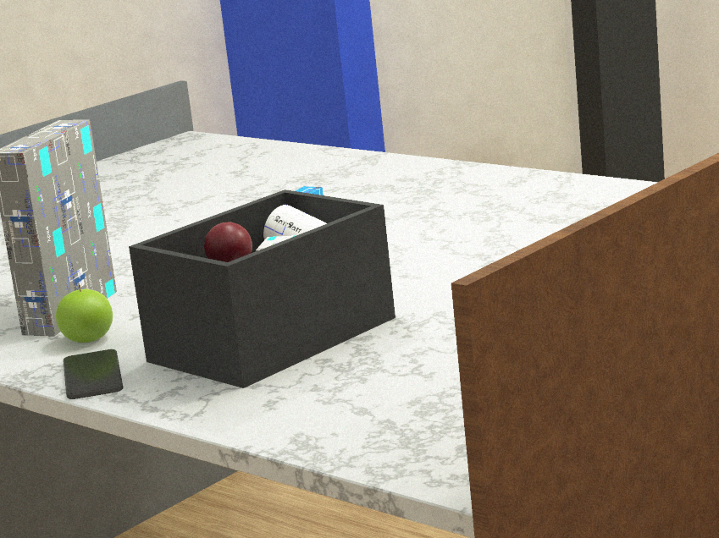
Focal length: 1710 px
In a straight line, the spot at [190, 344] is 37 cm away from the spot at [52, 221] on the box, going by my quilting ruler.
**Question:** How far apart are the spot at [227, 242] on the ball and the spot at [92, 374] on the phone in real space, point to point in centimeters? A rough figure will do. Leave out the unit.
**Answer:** 27

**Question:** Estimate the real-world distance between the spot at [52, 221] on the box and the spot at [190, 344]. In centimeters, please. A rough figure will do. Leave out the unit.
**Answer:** 37

